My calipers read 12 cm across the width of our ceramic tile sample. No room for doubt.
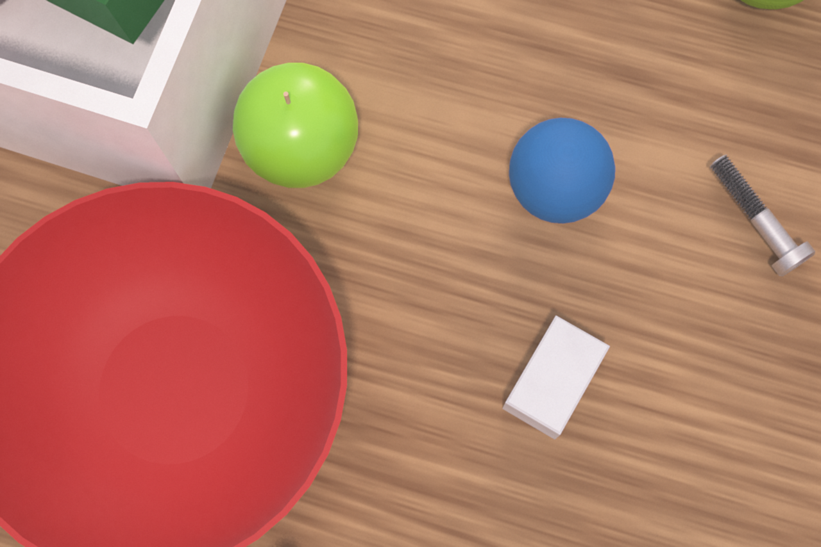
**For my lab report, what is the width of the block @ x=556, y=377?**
3.2 cm.

